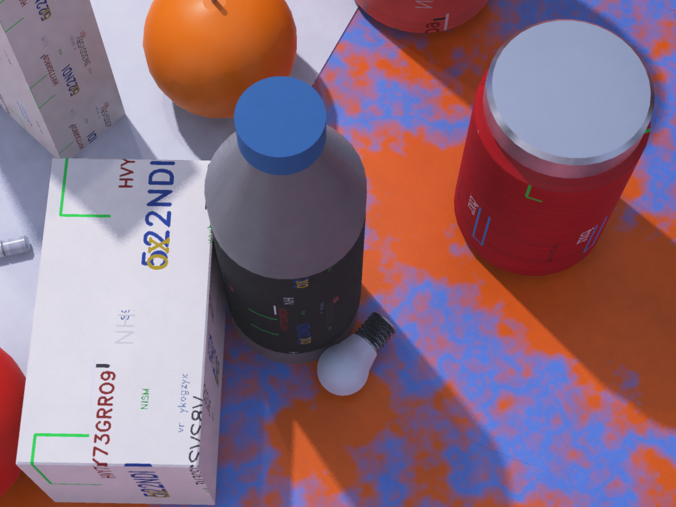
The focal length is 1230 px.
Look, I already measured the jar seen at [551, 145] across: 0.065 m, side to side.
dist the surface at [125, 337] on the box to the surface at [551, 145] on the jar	0.169 m
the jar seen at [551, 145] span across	0.065 m
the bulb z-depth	0.499 m
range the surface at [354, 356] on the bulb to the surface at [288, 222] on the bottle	0.112 m
